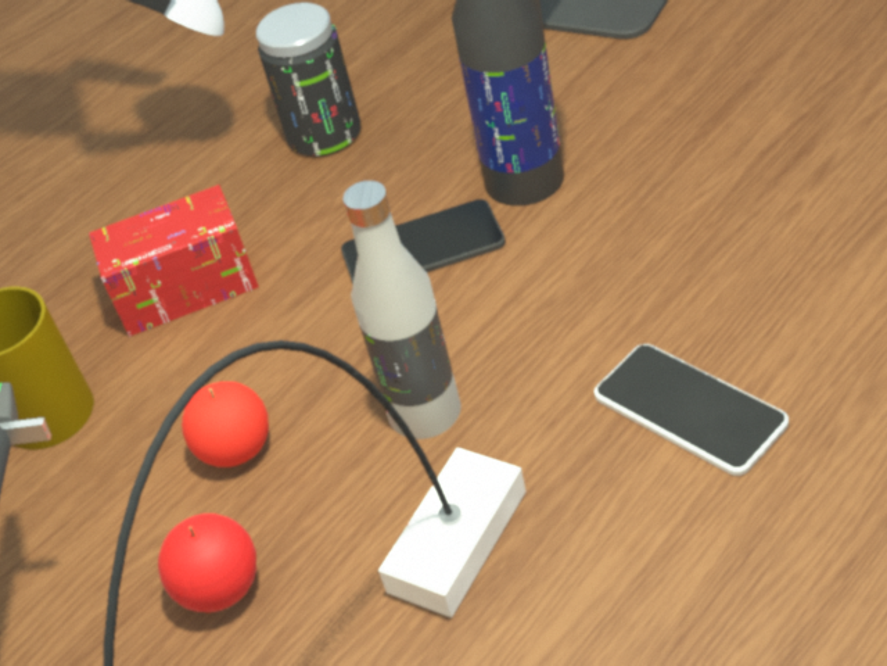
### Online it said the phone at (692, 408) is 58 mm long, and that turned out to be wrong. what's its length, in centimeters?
~13.9 cm.

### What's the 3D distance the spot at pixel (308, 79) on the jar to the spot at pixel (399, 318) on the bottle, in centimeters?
~39.4 cm.

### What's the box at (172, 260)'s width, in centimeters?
~12.4 cm.

